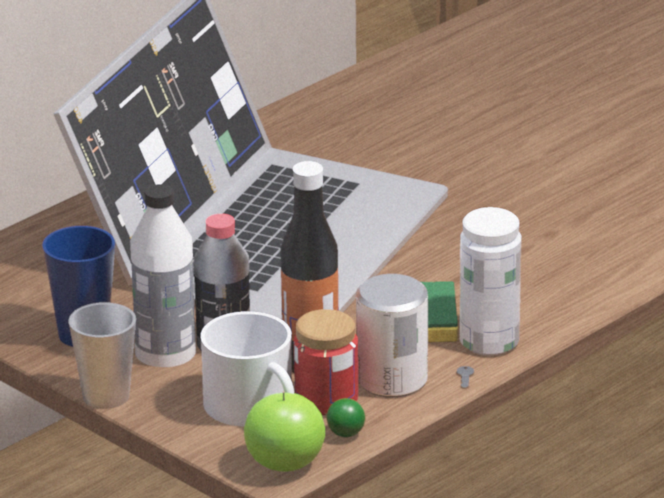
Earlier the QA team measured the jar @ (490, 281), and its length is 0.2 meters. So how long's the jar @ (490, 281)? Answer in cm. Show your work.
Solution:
Real span = 20.0 cm, as given
So the length is 20.0 cm.
